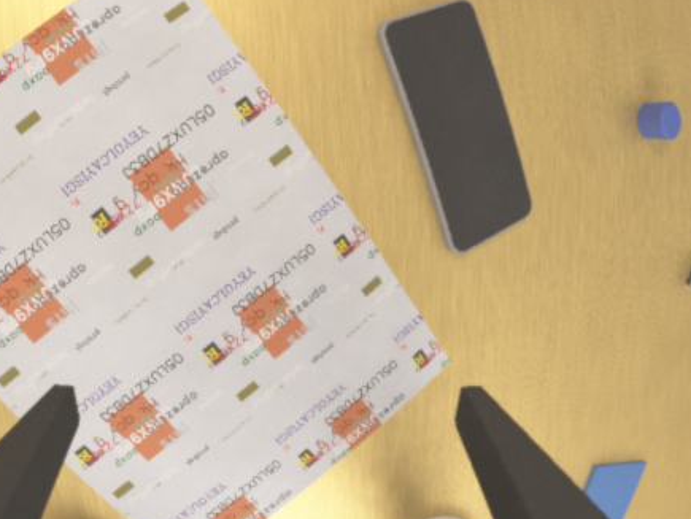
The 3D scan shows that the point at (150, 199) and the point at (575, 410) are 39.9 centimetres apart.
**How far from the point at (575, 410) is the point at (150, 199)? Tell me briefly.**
Straight line: 39.9 centimetres.

